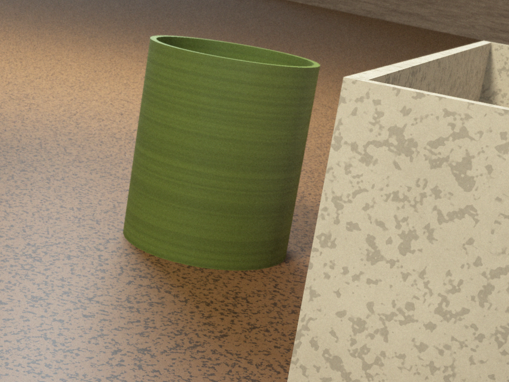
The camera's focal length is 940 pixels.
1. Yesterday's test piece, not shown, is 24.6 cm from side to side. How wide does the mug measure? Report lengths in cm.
8.3 cm
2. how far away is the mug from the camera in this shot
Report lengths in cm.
43.6 cm
